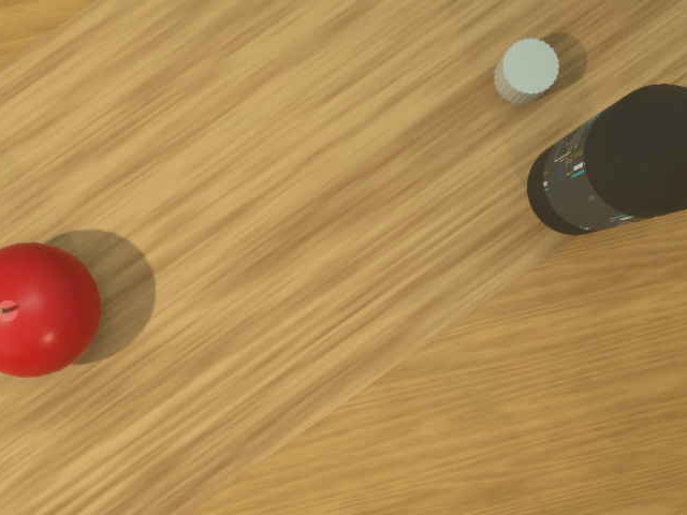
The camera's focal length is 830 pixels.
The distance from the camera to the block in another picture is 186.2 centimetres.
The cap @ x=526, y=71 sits 49.7 centimetres from the camera.
